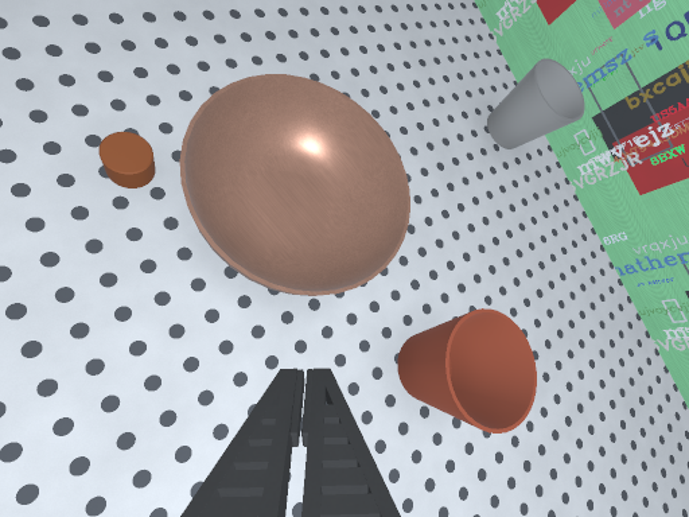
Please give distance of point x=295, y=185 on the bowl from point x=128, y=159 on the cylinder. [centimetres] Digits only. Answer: 13.5
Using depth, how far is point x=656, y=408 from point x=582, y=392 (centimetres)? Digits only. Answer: 14.4
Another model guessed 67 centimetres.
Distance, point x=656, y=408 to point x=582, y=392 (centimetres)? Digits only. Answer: 14.4
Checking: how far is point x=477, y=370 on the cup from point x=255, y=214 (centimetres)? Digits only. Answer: 24.7
